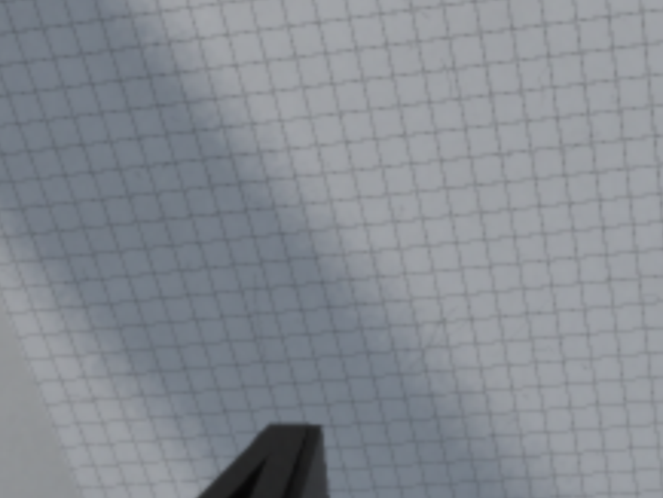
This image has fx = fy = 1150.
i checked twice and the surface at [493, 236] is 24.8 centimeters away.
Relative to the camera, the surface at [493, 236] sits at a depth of 24.8 centimeters.
